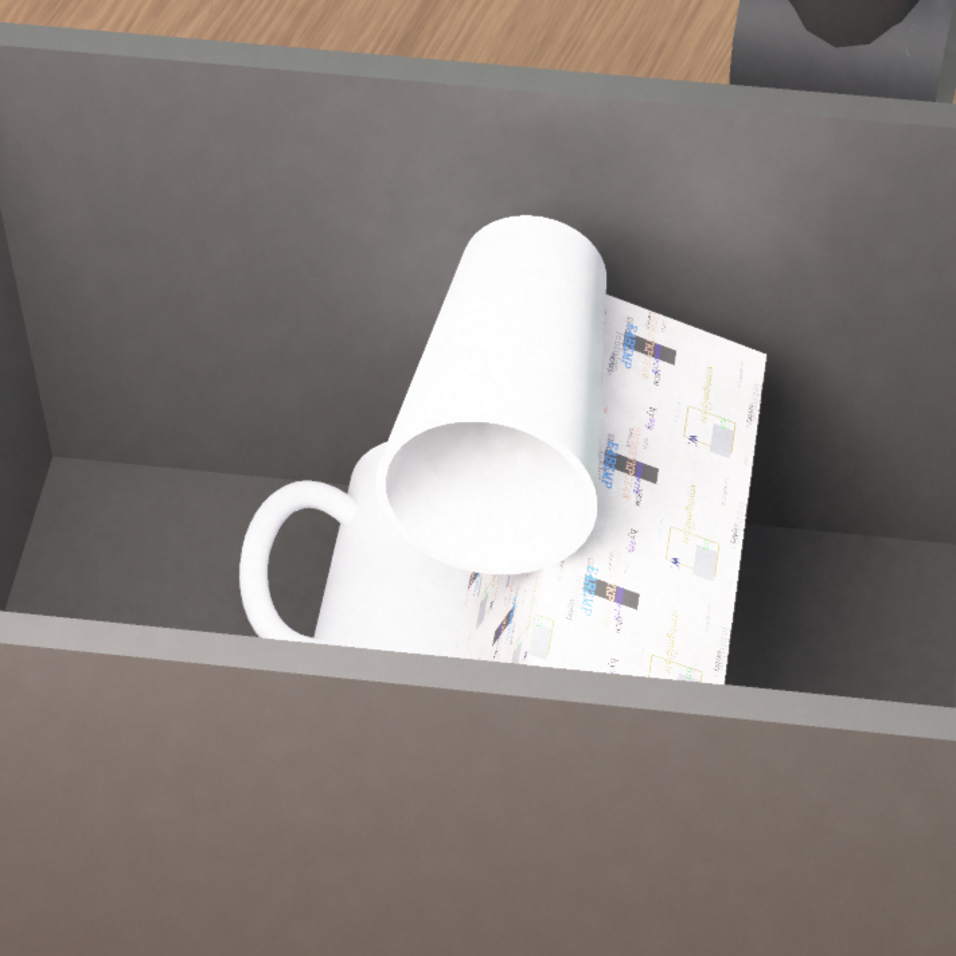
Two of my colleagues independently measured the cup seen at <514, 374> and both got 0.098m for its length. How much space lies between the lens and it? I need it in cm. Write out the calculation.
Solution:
Actual size ≈ 9.8 cm (given)
Opposite edges: (483, 571), (498, 221)
Size in pixels = sqrt((498 - 483)^2 + (571 - 221)^2) = 350 px
Focal length ≈ 3220 px
Depth = focal length * actual size / size in pixels = 3220 * 9.8 / 350 = 90.2 cm
